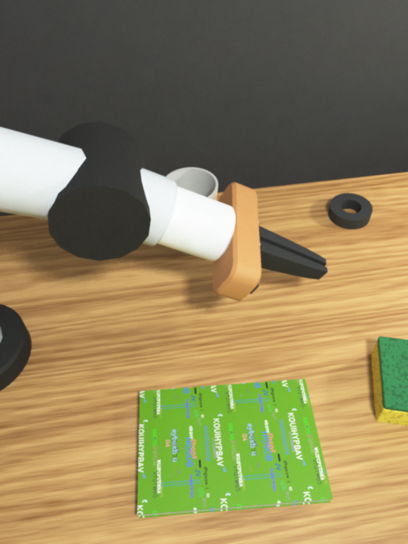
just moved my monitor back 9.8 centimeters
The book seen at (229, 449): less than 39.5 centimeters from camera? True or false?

false

